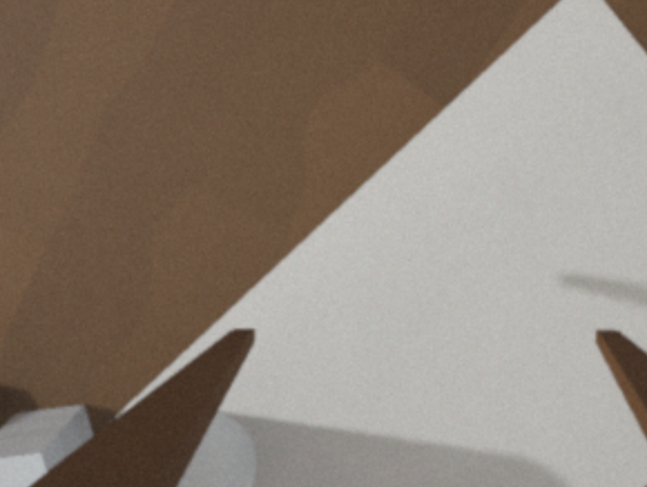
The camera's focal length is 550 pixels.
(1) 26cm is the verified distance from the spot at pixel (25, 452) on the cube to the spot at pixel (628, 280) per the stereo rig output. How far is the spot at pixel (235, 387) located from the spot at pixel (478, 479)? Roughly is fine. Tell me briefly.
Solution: I get 12cm.
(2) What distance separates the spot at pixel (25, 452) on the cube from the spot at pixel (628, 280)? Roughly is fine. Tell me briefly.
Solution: According to the information above, 26cm.
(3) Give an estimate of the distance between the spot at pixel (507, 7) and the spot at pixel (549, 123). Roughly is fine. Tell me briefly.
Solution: Straight line: 5cm.
